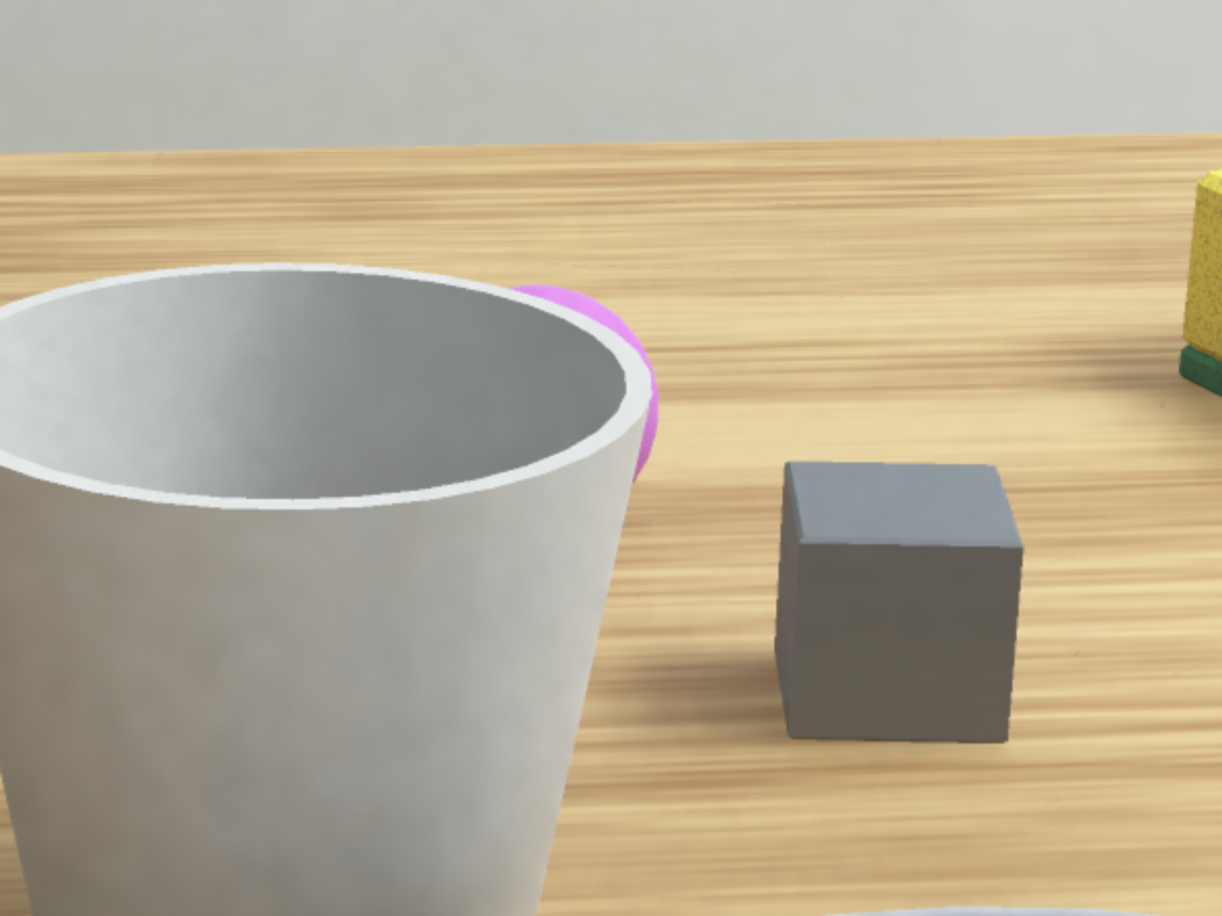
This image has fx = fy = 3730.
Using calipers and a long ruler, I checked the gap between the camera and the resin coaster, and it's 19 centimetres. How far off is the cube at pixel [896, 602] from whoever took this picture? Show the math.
Real span: about 3.6 cm
Endpoints: (778, 599), (1018, 605)
Apparent span = sqrt((1018 - 778)^2 + (605 - 599)^2) = 240 px
Depth = focal length * real span / apparent span = 3730 * 3.6 / 240 = 56.0 cm
